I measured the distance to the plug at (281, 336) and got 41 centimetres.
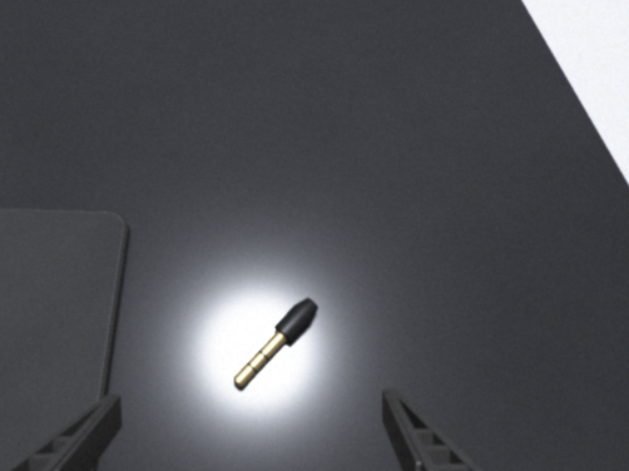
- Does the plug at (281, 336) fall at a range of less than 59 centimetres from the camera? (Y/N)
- Y
